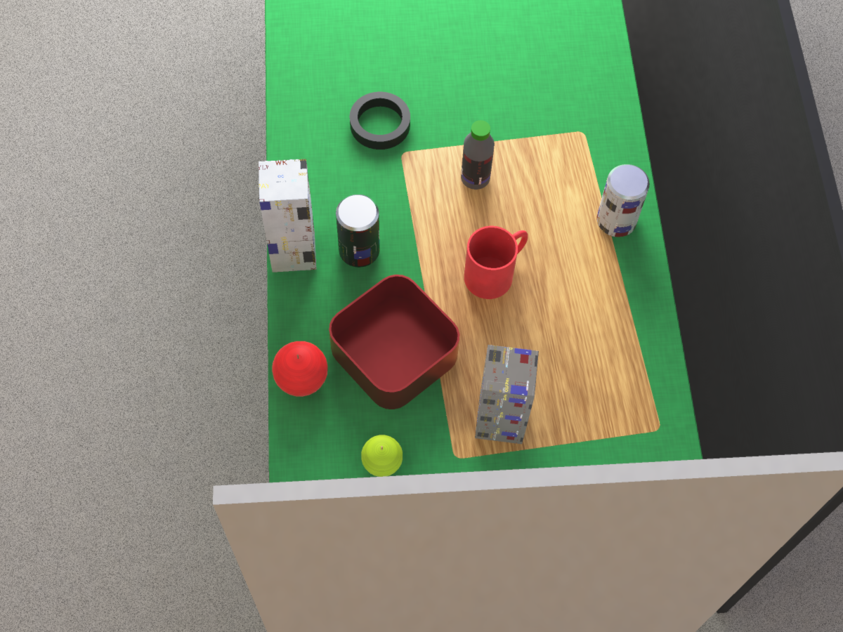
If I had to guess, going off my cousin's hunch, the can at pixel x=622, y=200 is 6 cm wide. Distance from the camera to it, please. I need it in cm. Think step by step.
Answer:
Real size ≈ 6.3 cm
Endpoints: (602, 194), (641, 207)
Size in pixels = √((641 - 602)² + (207 - 194)²) = 41 px
Focal length ≈ 1220 px
Distance = focal length · real size / size in pixels = 1220 · 6.3 / 41 = 187.5 cm
